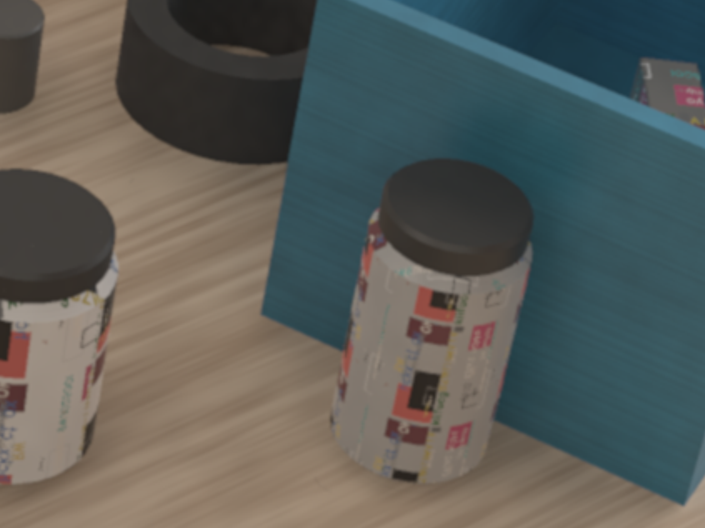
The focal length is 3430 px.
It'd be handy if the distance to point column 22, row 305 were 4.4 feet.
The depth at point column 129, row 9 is 5.1 feet.
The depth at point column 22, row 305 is 4.3 feet.
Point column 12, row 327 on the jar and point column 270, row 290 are 0.6 feet apart.
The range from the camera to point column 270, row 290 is 4.8 feet.
